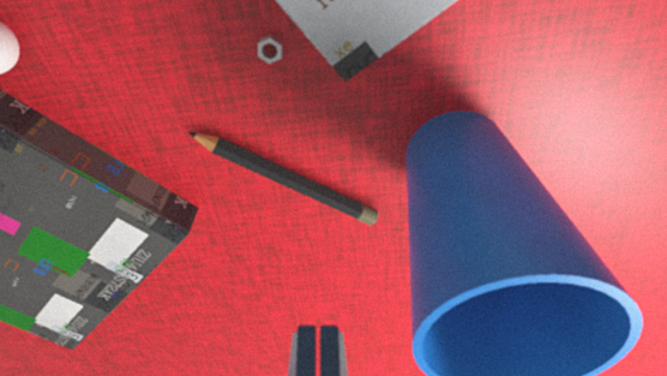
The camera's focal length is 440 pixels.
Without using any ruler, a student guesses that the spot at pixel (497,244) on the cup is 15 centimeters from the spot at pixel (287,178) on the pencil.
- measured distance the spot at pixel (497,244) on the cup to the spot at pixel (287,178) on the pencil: 11 centimeters
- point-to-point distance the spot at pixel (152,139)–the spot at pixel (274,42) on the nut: 8 centimeters
